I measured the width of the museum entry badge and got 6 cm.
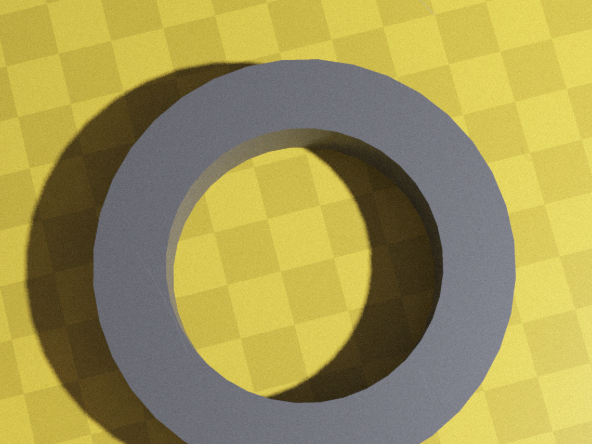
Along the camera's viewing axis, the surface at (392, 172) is 41 cm out.
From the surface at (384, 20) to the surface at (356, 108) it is 4 cm.
